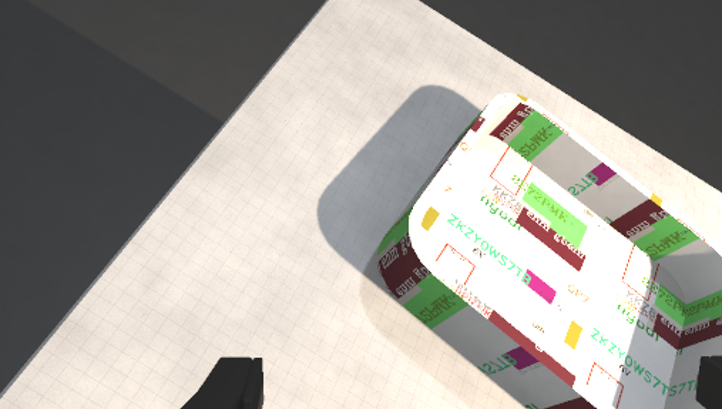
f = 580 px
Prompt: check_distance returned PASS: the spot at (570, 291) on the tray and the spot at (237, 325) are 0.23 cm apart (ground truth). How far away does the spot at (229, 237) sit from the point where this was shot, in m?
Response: 0.318 m.

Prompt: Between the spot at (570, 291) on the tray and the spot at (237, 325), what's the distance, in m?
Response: I think there's been a mix-up: it looks like 0.226 m, not 0.23 cm.

